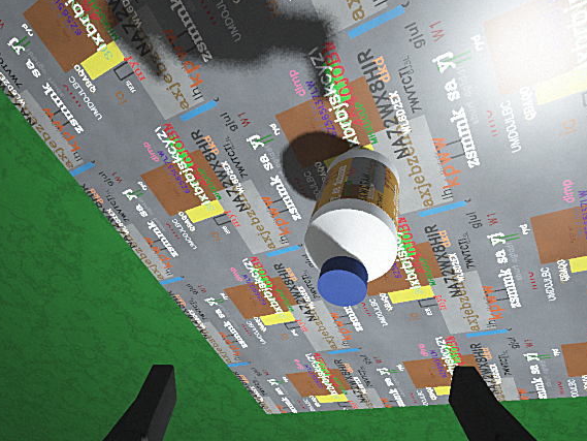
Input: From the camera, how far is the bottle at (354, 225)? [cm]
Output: 25.2
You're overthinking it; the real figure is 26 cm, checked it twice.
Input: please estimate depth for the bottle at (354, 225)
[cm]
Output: 26
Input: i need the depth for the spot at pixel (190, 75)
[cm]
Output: 33.8
